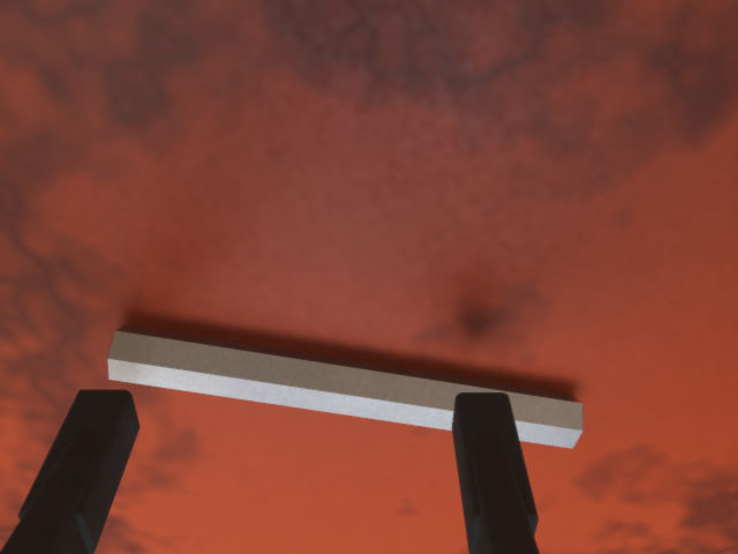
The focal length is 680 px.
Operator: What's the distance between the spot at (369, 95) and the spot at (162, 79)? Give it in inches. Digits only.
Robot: 1.1
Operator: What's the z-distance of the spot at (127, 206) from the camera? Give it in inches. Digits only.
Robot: 4
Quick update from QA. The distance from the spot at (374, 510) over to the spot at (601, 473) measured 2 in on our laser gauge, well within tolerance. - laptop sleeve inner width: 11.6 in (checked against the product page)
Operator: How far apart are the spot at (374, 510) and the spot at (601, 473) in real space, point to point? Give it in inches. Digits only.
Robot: 2
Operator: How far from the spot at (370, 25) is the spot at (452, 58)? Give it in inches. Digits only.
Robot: 0.5
